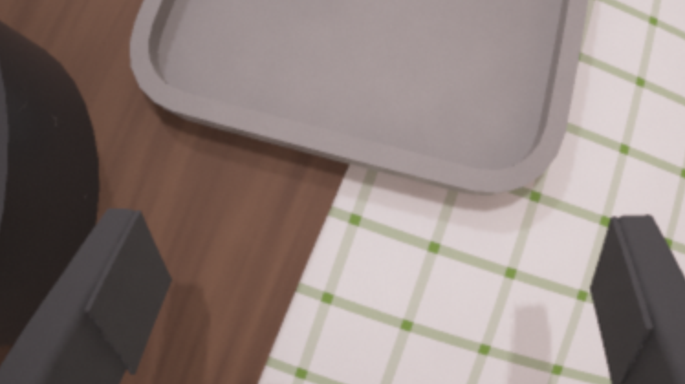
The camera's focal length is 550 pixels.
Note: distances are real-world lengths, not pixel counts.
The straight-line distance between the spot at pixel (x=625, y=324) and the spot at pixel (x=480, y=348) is 74 millimetres.
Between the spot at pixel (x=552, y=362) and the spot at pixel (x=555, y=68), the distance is 87 millimetres.
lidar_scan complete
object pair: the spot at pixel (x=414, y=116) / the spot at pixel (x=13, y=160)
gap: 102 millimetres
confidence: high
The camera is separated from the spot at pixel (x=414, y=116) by 146 millimetres.
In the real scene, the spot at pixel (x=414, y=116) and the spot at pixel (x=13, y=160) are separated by 102 millimetres, point to point.
